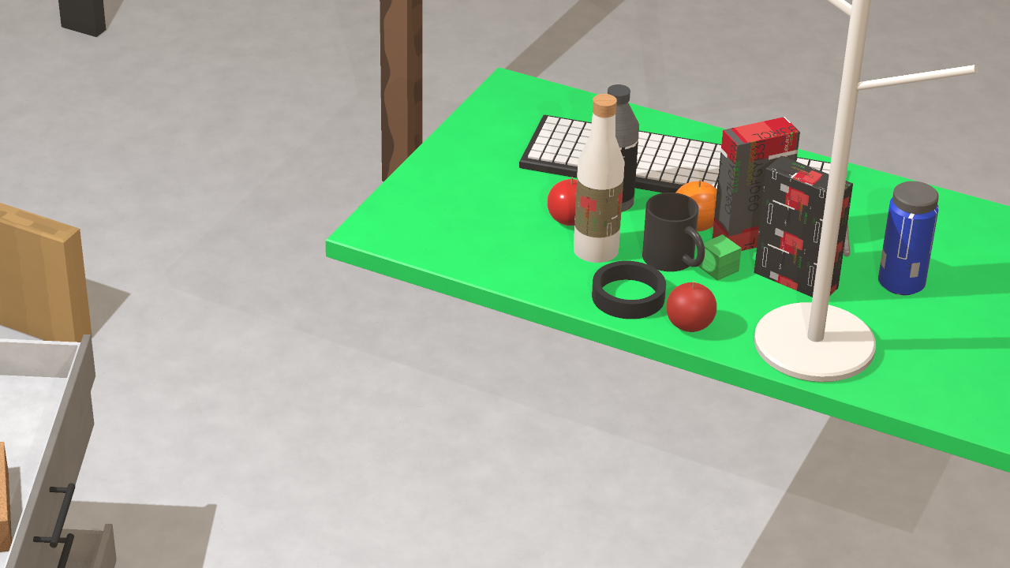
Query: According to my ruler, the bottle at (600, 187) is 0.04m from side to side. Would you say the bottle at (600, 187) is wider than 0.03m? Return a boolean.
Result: True
